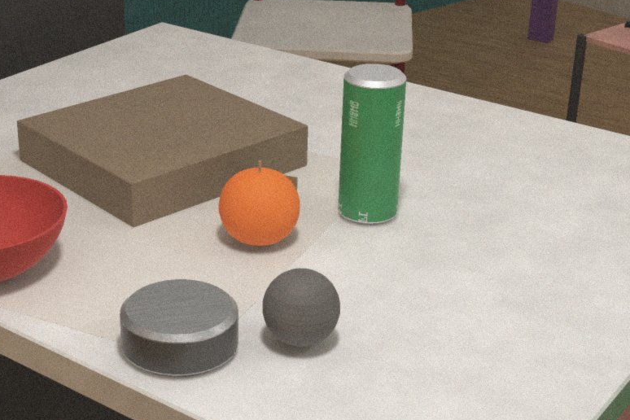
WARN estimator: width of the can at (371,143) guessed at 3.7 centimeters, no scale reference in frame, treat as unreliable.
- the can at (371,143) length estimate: 14 centimeters
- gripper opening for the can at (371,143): 5.1 centimeters
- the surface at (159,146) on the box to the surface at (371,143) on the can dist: 20.4 centimeters
